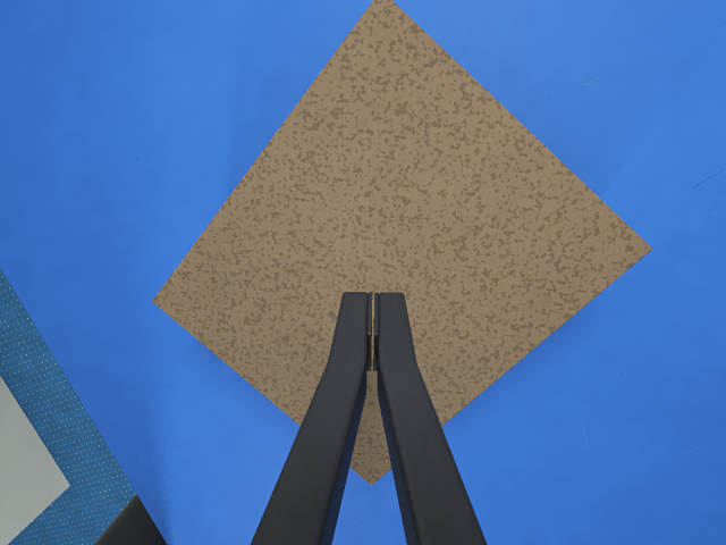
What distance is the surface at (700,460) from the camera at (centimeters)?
27.7

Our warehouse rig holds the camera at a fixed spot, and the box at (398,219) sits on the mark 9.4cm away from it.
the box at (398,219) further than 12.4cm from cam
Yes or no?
No

